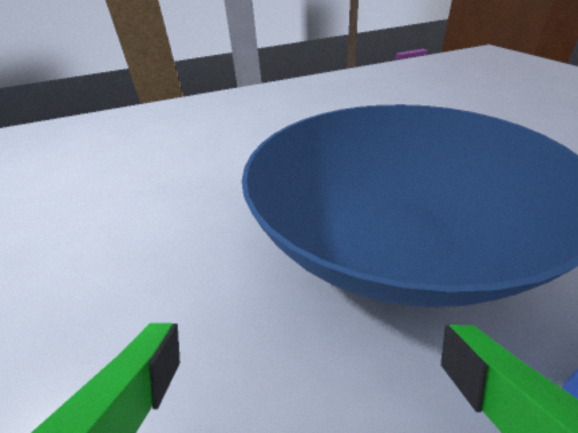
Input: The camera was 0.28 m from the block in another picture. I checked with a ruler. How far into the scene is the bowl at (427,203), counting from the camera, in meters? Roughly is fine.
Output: Approx. 0.25 m
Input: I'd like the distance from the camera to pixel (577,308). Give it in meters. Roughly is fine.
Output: Approx. 0.18 m
